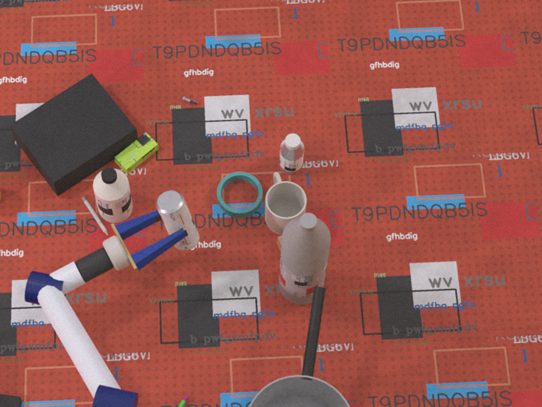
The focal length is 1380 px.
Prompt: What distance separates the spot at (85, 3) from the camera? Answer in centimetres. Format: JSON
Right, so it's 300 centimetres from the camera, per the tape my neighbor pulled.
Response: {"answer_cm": 300}

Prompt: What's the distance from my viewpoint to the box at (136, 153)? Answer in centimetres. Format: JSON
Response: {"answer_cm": 283}

